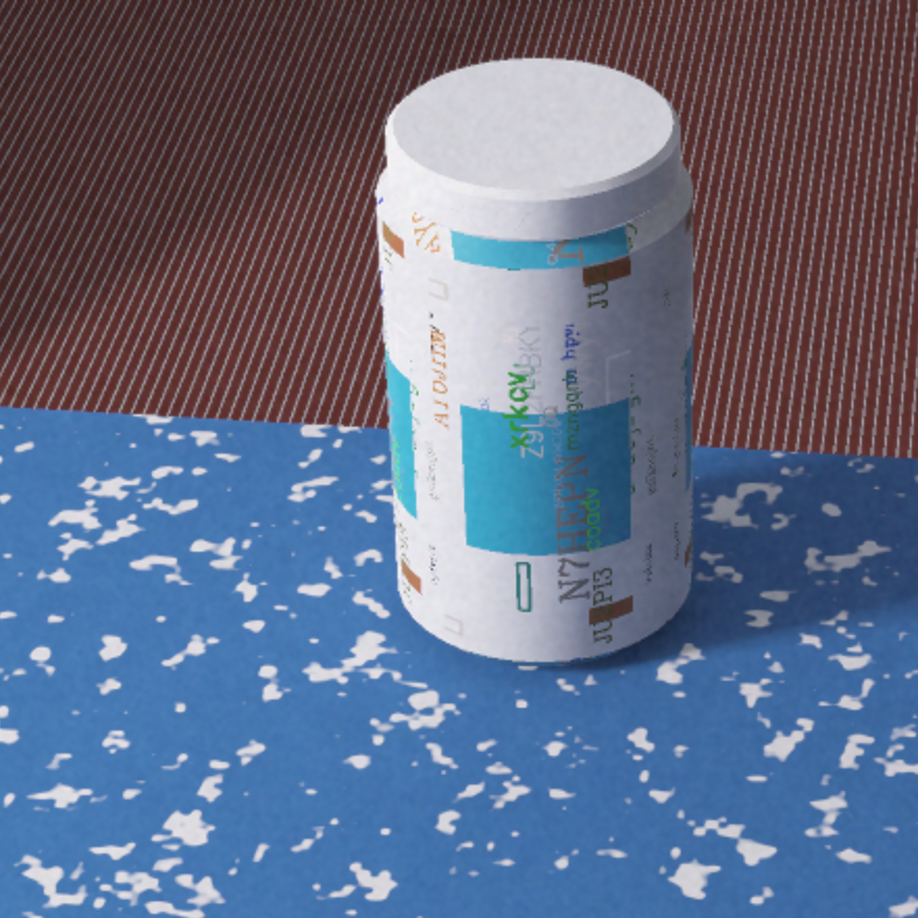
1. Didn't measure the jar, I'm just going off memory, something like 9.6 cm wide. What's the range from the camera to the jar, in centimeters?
91.5
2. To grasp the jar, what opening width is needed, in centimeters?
8.2
